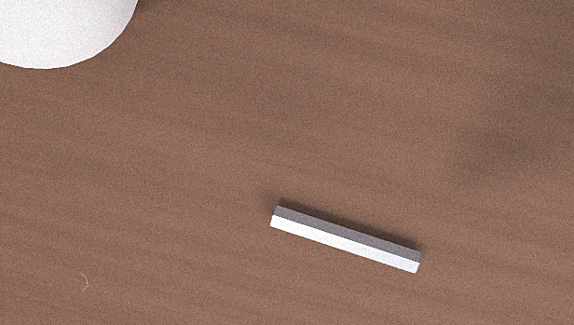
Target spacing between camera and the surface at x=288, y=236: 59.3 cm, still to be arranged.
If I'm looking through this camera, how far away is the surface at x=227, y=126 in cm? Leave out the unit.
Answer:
19.7
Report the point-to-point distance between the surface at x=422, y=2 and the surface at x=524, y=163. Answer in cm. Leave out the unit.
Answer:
6
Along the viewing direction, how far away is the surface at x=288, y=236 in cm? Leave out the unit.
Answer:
20.6
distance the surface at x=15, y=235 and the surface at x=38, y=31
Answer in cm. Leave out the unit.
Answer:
11.2
